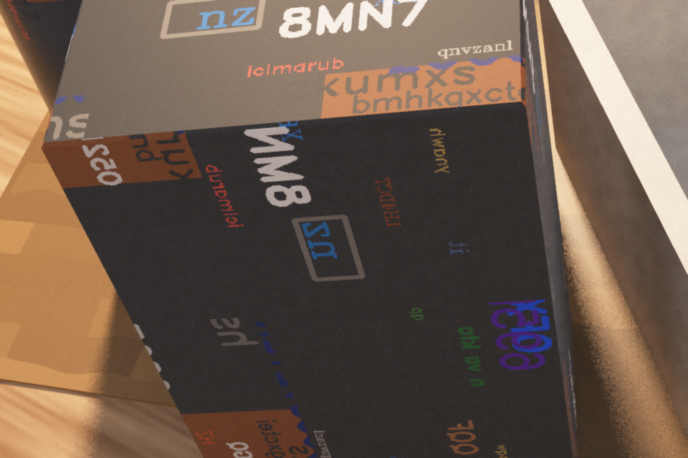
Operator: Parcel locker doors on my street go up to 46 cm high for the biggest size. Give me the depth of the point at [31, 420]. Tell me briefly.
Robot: Relative to the camera, the point at [31, 420] sits at a depth of 44 cm.
